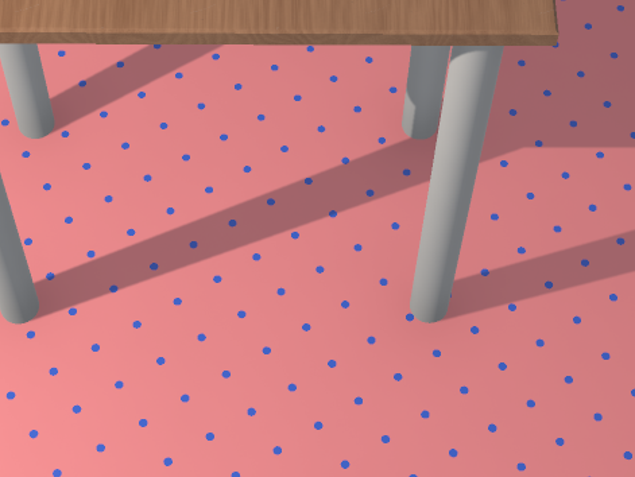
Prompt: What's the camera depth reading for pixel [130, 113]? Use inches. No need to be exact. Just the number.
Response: 28

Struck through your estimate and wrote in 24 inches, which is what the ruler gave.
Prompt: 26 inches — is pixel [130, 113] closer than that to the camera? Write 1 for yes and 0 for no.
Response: 1

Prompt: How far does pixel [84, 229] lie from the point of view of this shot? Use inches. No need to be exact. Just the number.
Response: 23

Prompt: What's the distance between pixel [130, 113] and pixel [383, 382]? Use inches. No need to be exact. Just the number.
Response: 6

